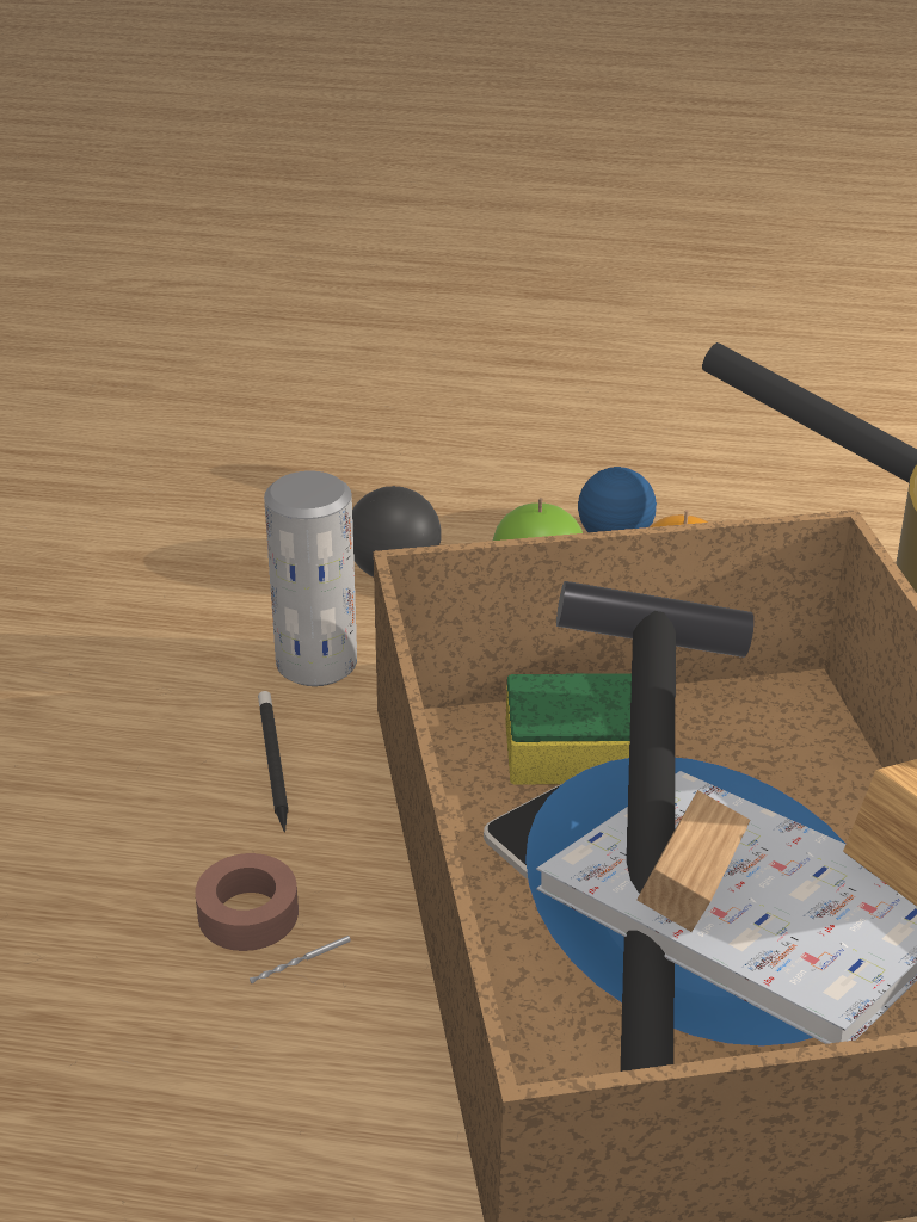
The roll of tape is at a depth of 33 inches.
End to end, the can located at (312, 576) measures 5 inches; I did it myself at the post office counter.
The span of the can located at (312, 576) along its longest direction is 5 inches.
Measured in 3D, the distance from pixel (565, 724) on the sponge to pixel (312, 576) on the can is 7 inches.
